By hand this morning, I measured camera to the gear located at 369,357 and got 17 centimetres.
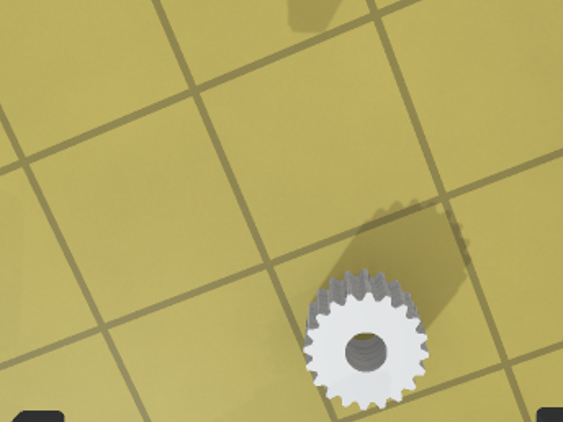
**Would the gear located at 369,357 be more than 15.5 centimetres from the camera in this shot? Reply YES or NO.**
YES

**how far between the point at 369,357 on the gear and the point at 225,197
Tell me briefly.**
Straight line: 5.5 centimetres.

